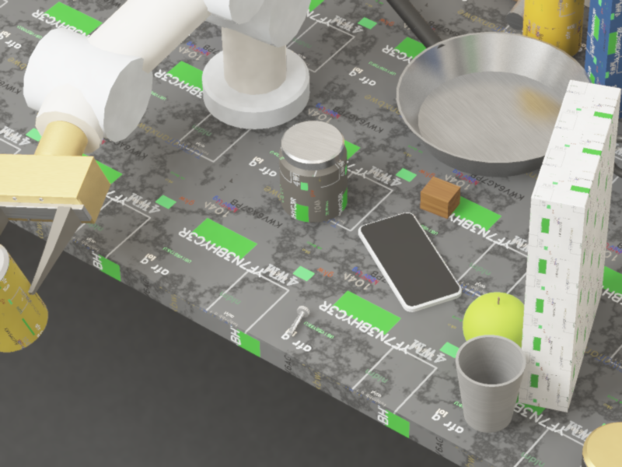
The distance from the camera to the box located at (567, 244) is 2.43 m.
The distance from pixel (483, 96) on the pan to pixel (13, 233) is 1.08 m.
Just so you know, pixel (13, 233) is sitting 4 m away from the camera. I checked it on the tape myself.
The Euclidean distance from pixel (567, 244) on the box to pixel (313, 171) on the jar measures 0.45 m.
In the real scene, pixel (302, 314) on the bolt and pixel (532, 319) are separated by 0.32 m, point to point.
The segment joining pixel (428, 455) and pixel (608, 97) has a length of 1.12 m.
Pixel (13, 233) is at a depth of 4 m.
